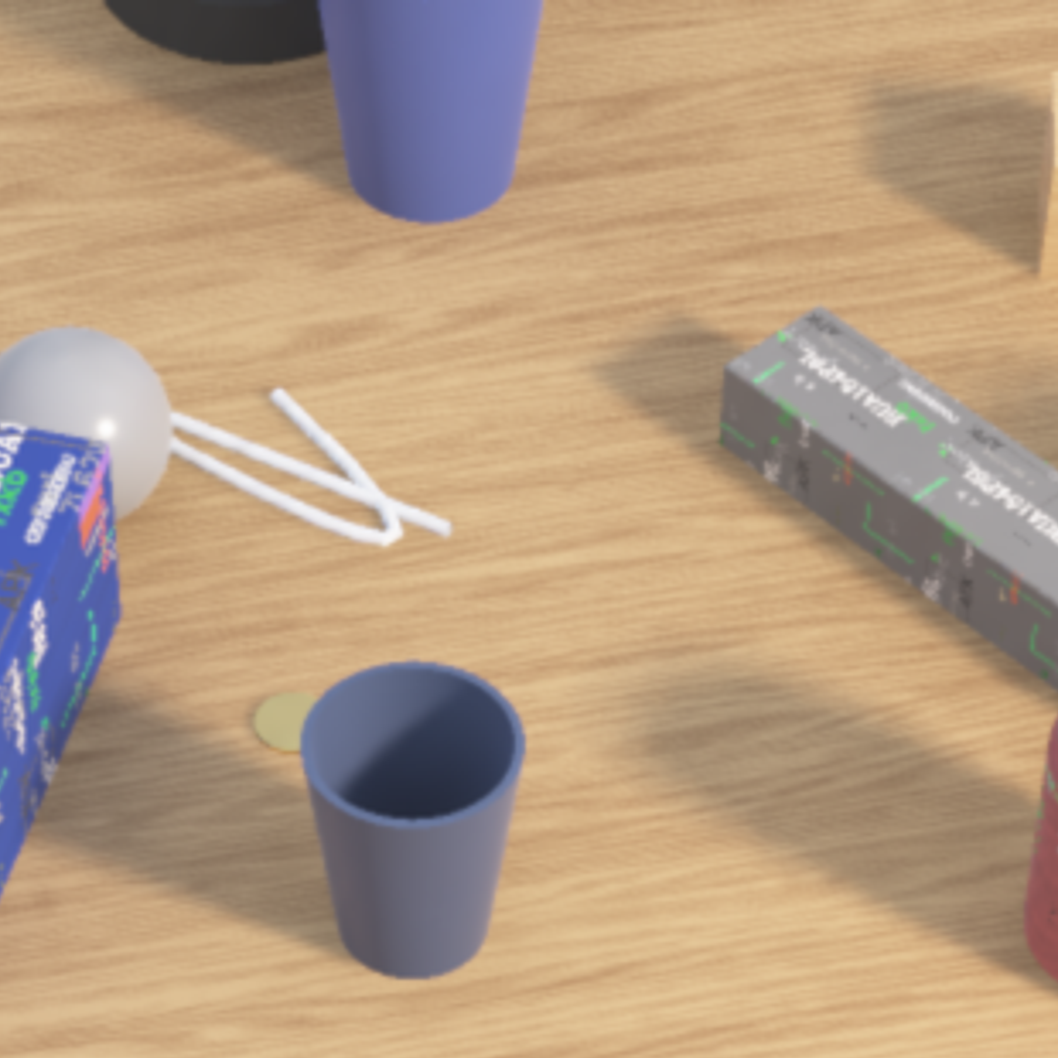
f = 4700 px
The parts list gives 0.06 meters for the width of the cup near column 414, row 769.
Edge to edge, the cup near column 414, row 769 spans 0.06 meters.
